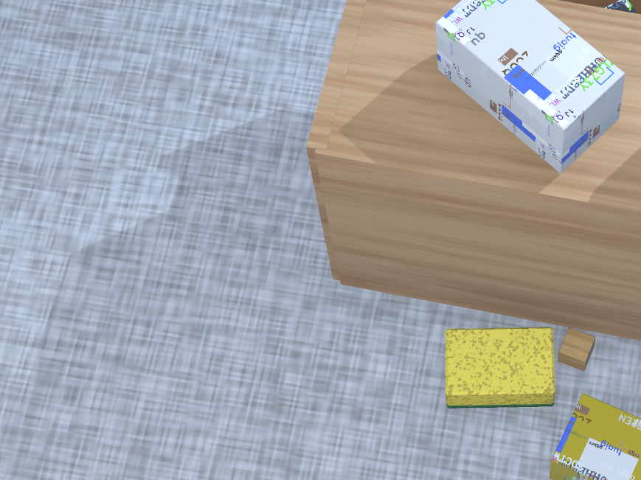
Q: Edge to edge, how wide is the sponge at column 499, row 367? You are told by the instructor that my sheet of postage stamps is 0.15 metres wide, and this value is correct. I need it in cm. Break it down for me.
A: Depth: about 152.6 cm
Edges: (446, 368), (553, 366)
Span in pixels = sqrt((553 - 446)^2 + (368 - 366)^2) = 107 px
Focal length: about 1810 px
True span = depth * span in pixels / focal length = 152.6 * 107 / 1810 = 9.0 cm
